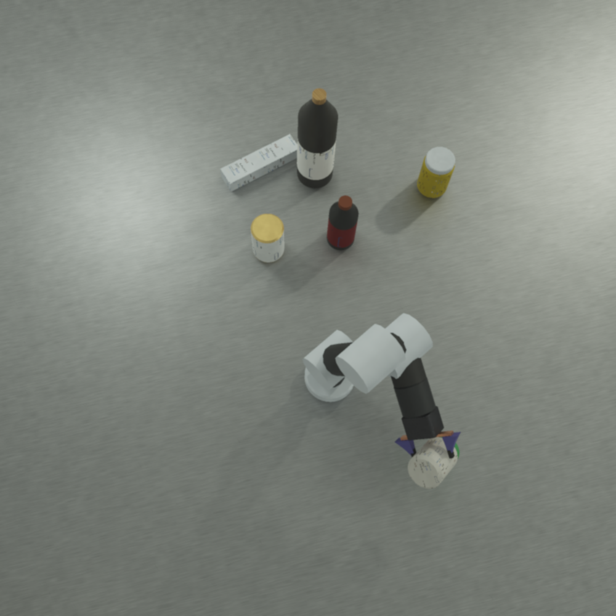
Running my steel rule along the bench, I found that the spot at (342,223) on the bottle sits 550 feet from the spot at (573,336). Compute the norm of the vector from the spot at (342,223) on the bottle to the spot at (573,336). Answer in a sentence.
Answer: I think there's been a mix-up: it looks like 1.9 feet, not 550 feet.
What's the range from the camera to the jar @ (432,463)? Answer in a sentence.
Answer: The depth is 4.6 feet.
